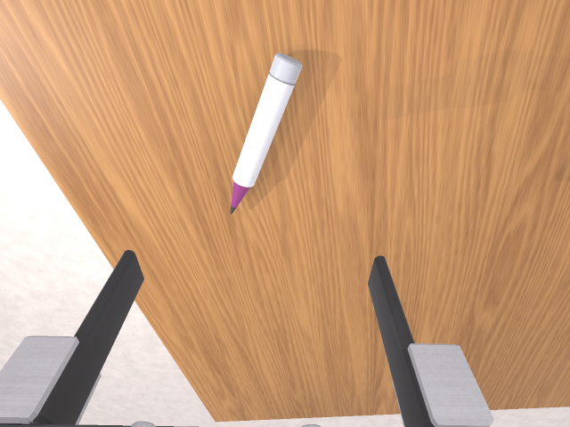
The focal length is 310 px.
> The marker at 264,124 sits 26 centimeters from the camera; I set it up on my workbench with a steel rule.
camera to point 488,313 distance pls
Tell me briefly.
Point 488,313 is at a depth of 42.5 centimeters.
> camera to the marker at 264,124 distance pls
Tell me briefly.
Along the camera's viewing axis, the marker at 264,124 is 26 centimeters out.
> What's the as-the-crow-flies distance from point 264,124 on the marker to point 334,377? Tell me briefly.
Measured point to point, point 264,124 on the marker and point 334,377 are 45.5 centimeters apart.
